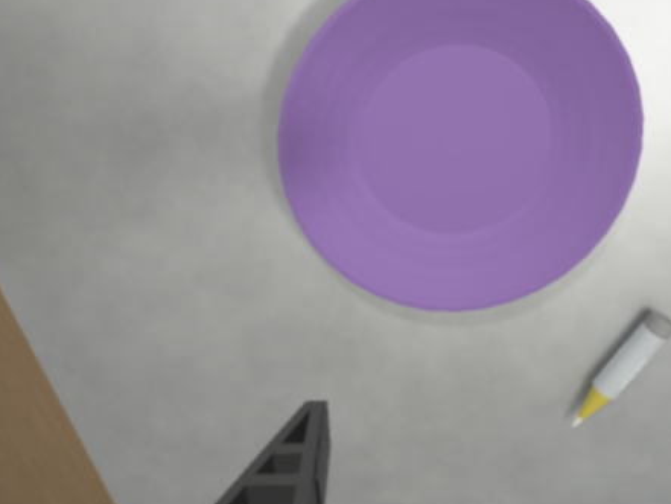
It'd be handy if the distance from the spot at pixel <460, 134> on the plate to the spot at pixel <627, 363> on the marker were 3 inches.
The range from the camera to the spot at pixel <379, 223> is 12.7 inches.
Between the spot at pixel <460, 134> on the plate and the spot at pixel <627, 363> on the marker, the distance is 6.6 inches.
